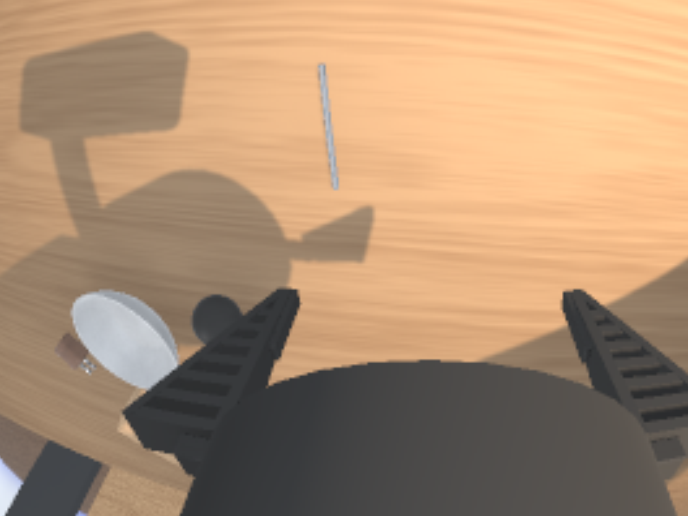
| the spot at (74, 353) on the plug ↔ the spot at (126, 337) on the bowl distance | 3.9 inches |
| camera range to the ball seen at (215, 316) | 13.5 inches |
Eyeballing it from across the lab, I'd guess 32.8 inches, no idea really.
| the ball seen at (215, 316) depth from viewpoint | 13.5 inches |
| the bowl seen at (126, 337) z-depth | 17.3 inches |
